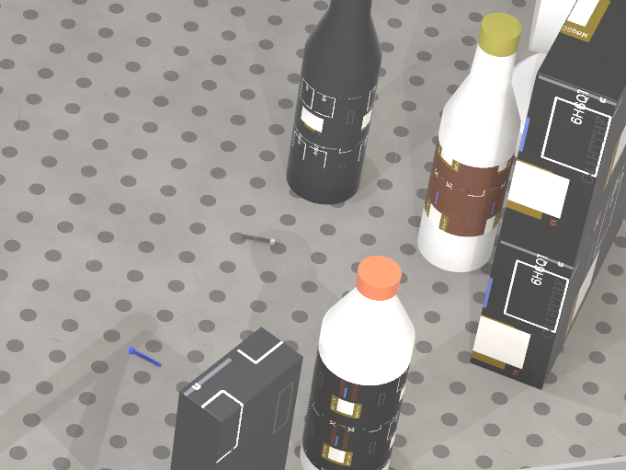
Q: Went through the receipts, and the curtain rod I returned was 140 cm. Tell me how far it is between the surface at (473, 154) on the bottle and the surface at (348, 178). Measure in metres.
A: roughly 0.15 m
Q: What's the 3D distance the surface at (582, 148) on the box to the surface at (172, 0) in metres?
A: roughly 0.55 m
